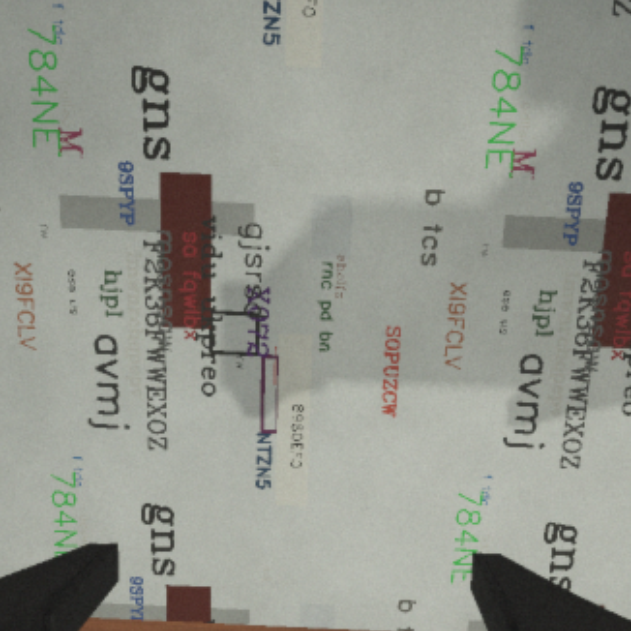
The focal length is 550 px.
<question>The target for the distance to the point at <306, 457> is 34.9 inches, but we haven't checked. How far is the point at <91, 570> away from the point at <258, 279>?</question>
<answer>approximately 3.9 inches</answer>
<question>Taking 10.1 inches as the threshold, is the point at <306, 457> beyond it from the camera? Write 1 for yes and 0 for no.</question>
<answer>0</answer>
